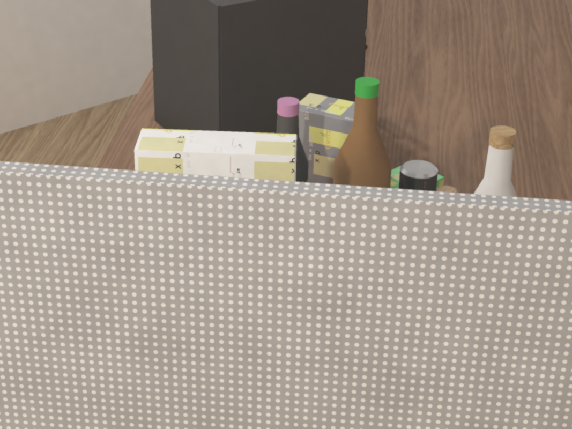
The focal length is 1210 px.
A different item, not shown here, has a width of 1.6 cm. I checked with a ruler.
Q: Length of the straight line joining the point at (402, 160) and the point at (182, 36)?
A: ~41.6 cm
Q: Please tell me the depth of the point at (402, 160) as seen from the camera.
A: ~201.3 cm
